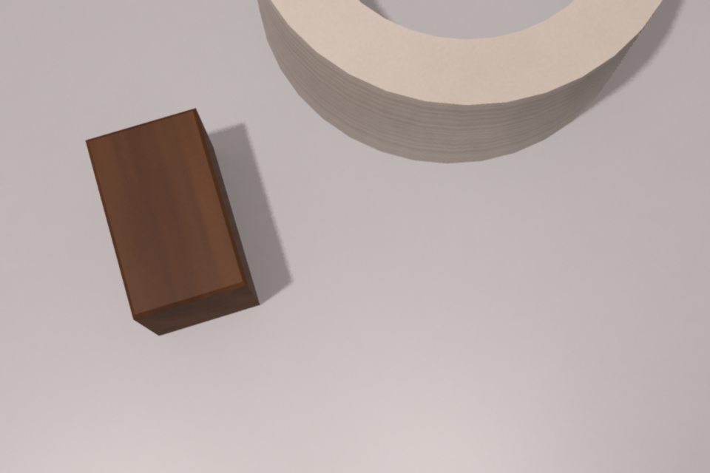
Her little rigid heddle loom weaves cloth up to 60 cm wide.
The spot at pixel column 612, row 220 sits 28 cm from the camera.
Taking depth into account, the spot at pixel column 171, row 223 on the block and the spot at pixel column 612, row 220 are 12 cm apart.
